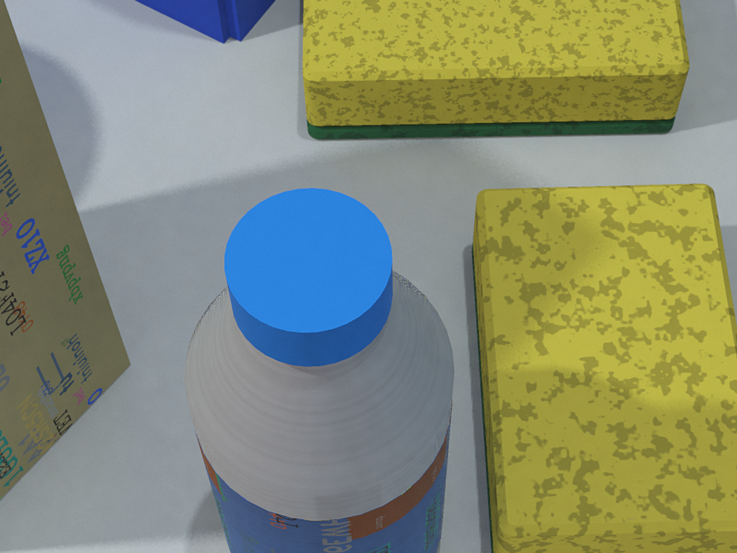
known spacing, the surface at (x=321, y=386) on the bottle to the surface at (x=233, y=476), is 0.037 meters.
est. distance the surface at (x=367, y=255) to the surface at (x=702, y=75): 0.245 meters
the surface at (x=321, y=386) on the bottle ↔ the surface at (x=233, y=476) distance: 0.037 meters
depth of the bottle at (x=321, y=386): 0.283 meters
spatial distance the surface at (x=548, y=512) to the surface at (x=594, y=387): 0.038 meters
